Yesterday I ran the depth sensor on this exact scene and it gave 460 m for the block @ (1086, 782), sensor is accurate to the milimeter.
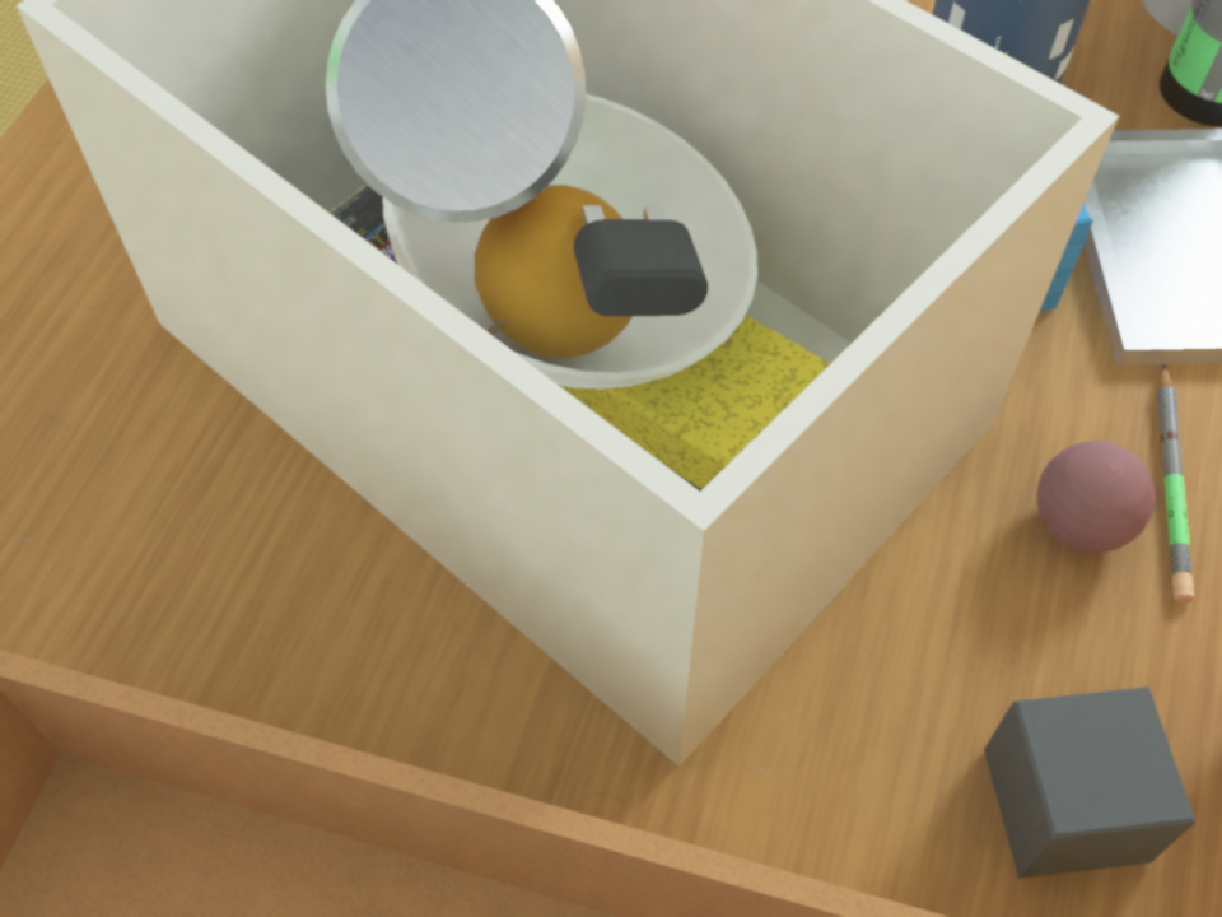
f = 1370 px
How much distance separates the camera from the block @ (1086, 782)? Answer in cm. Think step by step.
460 m can't be right, so I'll go by the picture.
True span ≈ 6.1 cm
Edge pixels: (998, 804), (1173, 757)
Span in the image = √((1173 − 998)² + (804 − 757)²) = 181 px
Depth = focal length × true span ÷ span in the image = 1370 × 6.1 ÷ 181 = 46.2 cm
